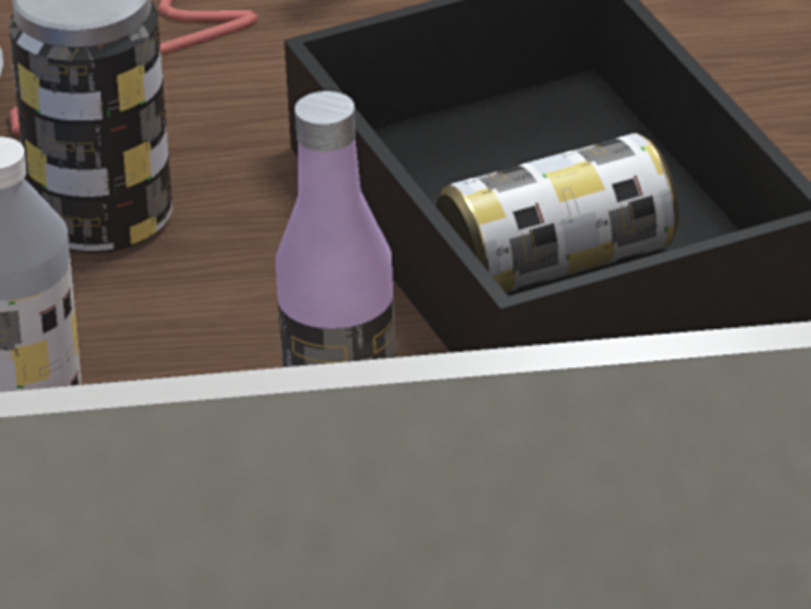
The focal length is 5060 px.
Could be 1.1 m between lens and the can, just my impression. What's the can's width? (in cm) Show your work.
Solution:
Depth ≈ 279.9 cm
Endpoints: (545, 159), (576, 272)
Size in pixels = √((576 - 545)² + (272 - 159)²) = 117 px
Physical size = depth × size in pixels / focal length = 279.9 × 117 / 5060 = 6.5 cm
